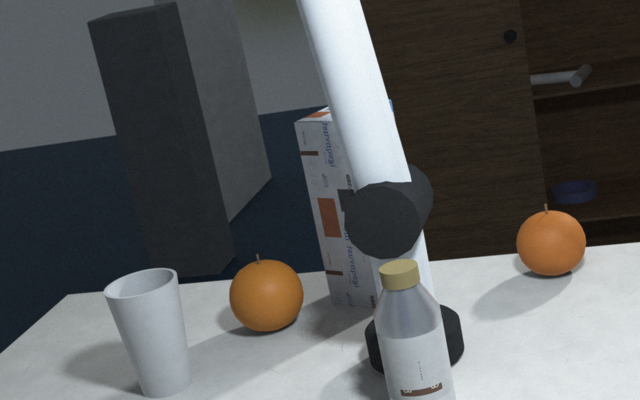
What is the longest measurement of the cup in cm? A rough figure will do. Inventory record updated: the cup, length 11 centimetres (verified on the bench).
11 centimetres
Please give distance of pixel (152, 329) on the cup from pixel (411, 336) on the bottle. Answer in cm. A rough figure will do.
~23 centimetres
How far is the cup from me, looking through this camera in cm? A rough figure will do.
~84 centimetres
